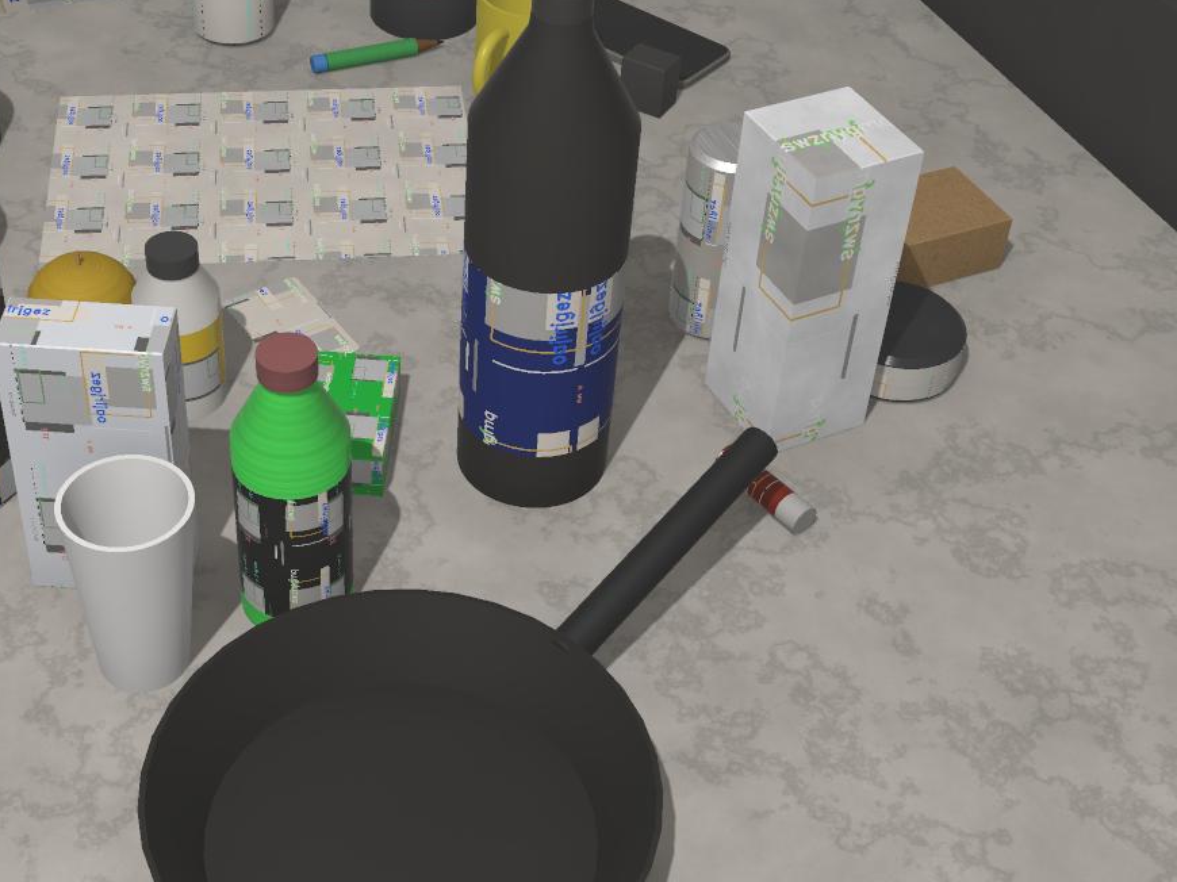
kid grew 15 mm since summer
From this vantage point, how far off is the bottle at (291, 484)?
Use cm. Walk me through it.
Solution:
True size ~ 5.8 cm
Opposite edges: (233, 481), (351, 473)
Apparent size = sqrt((351 - 233)**2 + (481 - 473)**2) = 118 px
Focal length ~ 1850 px
Depth = focal length * true size / apparent size = 1850 * 5.8 / 118 = 90.9 cm
